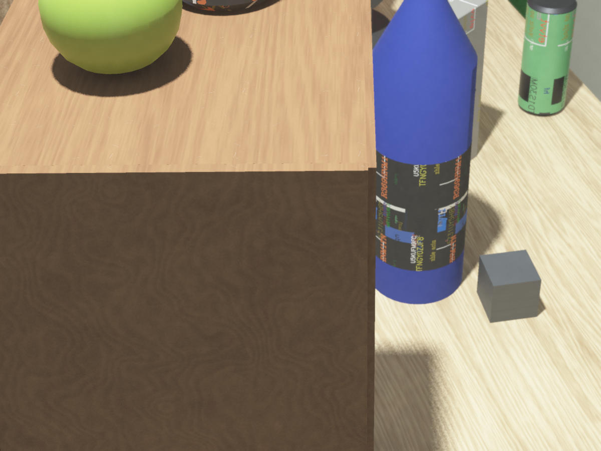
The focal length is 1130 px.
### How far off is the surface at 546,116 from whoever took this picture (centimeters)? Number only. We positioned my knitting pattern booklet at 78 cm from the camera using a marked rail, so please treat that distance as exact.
128.6

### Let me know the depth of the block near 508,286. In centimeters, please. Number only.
99.2

